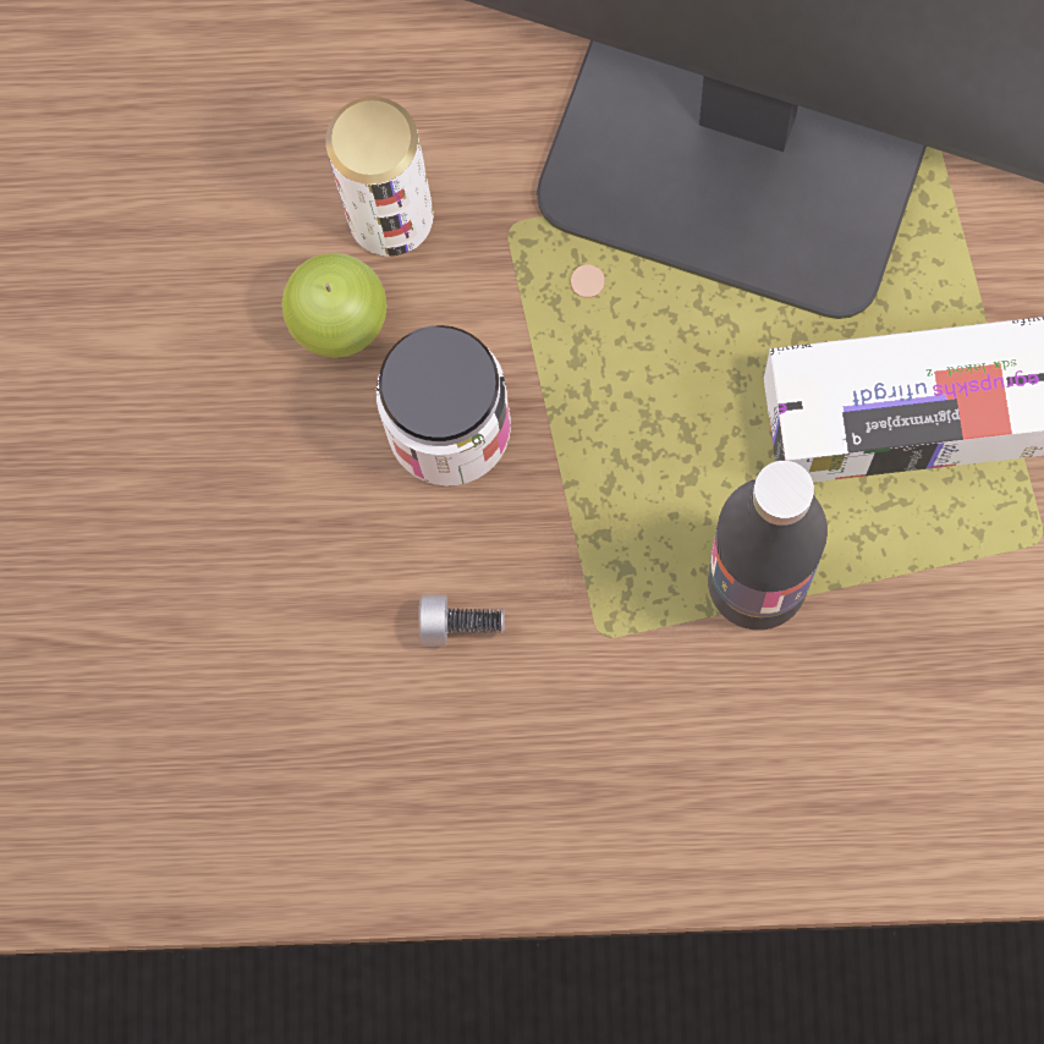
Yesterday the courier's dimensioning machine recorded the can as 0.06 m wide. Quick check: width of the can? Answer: 0.06 m
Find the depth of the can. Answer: 1.69 m
